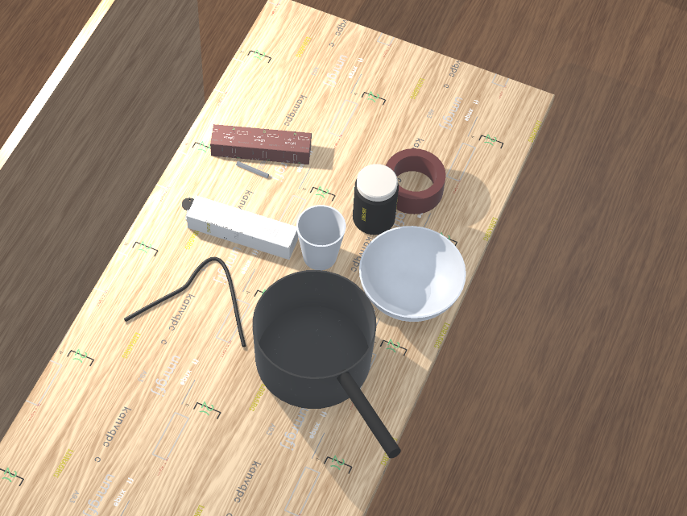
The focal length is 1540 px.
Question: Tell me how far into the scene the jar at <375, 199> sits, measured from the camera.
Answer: I'd estimate 2.61 m.

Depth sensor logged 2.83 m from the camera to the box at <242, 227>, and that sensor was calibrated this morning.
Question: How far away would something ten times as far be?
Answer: Going by the figure you gave, it's 28.3 m.

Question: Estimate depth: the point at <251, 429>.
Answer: The camera is 2.67 m from the point at <251, 429>.

